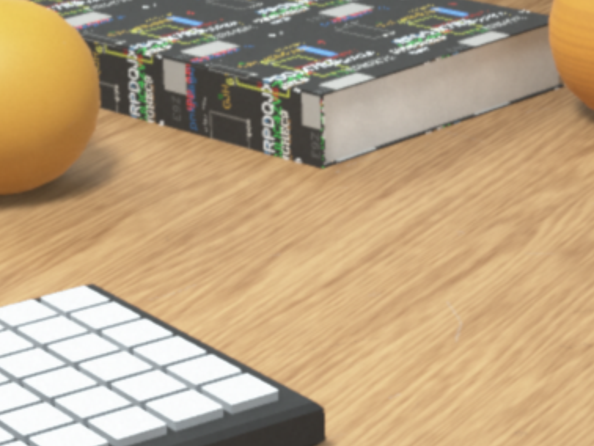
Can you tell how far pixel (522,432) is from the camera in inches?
28.5 inches

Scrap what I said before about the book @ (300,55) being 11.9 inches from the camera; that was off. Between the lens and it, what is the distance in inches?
39.8 inches

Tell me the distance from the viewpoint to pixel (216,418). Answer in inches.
27.8 inches

